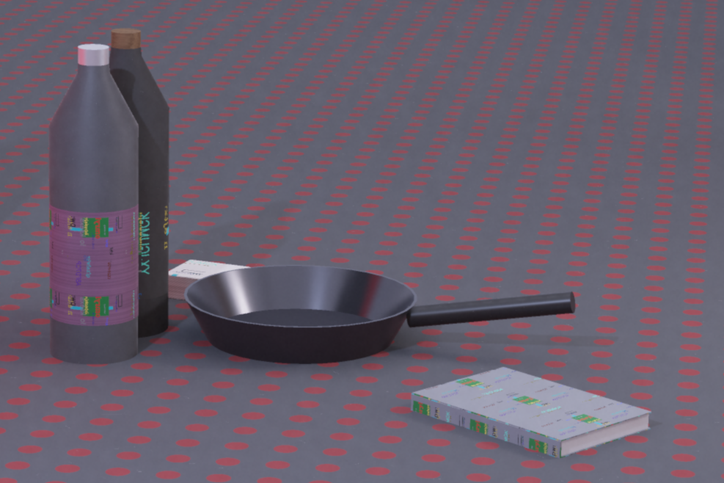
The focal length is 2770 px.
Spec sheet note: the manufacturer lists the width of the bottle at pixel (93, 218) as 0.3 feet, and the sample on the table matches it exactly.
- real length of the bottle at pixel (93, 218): 1.1 feet.
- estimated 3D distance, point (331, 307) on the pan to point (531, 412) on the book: 1.5 feet.
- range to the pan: 10.2 feet.
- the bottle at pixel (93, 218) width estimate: 0.3 feet.
